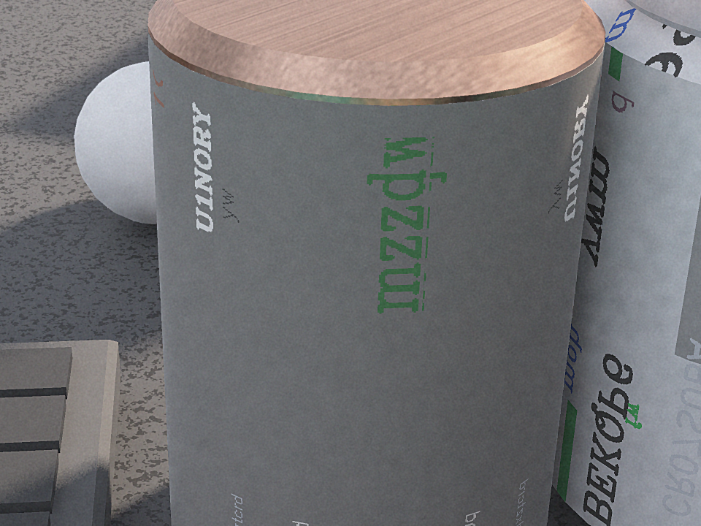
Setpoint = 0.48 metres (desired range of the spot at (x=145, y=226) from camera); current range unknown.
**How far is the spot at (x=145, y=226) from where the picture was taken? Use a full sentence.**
The spot at (x=145, y=226) is at a depth of 0.38 metres.

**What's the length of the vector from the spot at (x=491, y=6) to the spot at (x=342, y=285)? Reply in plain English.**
Straight-line distance, the spot at (x=491, y=6) to the spot at (x=342, y=285): 0.05 metres.

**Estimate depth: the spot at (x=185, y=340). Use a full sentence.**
The depth of the spot at (x=185, y=340) is 0.22 metres.

